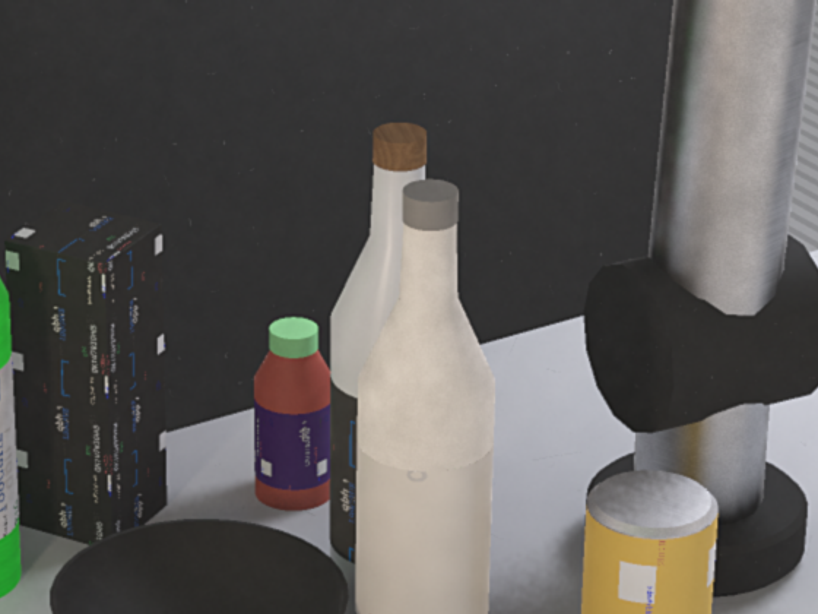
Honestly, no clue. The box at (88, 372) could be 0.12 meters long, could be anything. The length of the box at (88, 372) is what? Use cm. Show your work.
Depth ≈ 196.6 cm
Edges: (82, 206), (90, 544)
Size in the image = √((90 − 82)² + (544 − 206)²) = 338 px
Focal length ≈ 3220 px
Real size = depth × size in the image / focal length = 196.6 × 338 / 3220 = 20.6 cm
